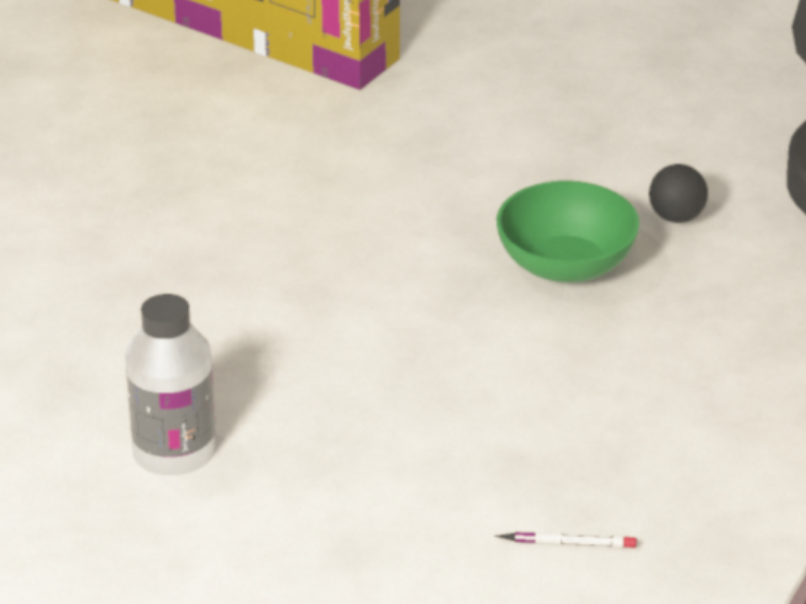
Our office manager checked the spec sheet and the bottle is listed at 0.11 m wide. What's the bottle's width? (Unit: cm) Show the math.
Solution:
Actual span ~ 11.0 cm (given)
No estimate is needed, so the answer is 11.0 cm.
